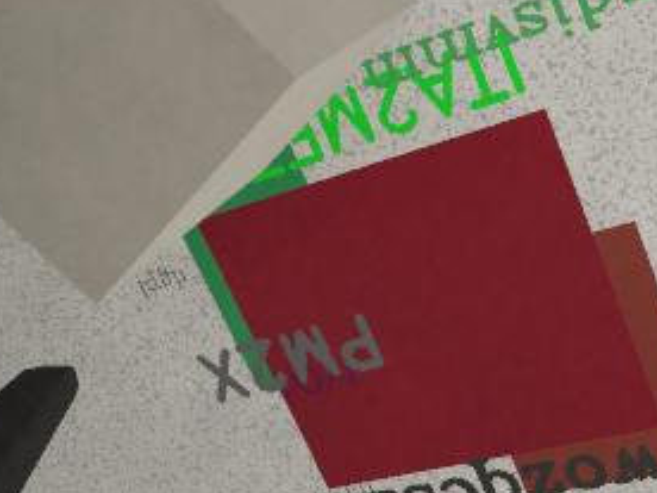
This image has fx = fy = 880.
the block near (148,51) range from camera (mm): 192
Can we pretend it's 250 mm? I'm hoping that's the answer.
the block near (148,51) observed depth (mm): 192
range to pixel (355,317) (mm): 317
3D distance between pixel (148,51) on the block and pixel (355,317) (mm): 150
